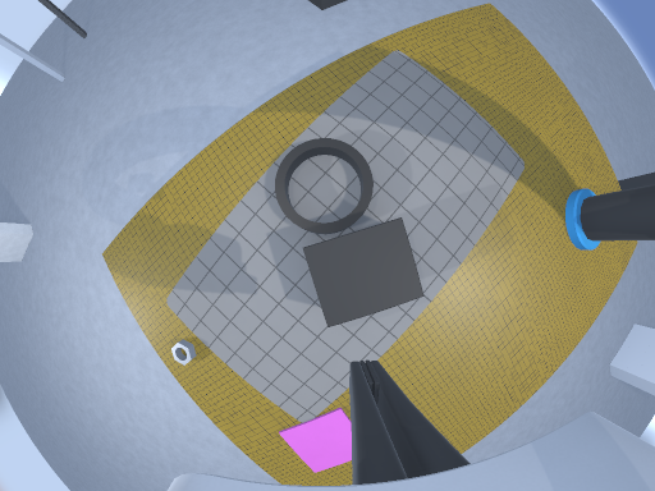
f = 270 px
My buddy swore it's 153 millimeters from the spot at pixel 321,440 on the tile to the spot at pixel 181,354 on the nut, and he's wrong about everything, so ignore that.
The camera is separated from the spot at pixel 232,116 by 1046 millimeters.
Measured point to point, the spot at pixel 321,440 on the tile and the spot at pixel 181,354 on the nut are 203 millimeters apart.
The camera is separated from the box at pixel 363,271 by 205 millimeters.
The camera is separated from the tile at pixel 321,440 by 268 millimeters.
